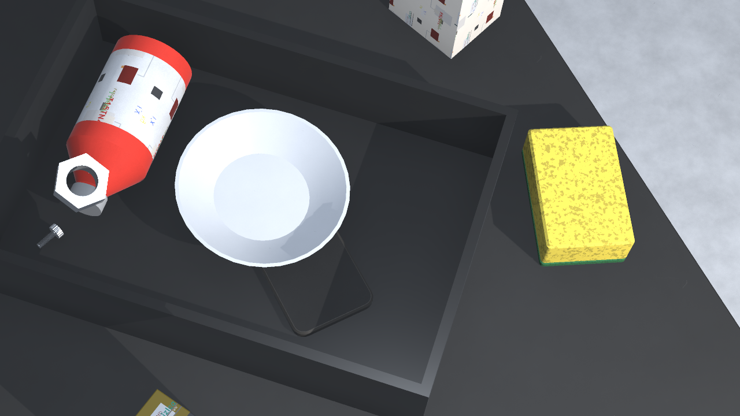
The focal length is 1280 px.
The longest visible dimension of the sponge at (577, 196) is 12 cm.
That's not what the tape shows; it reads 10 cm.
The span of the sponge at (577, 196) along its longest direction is 10 cm.
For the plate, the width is 12 cm.
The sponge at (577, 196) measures 7 cm across.
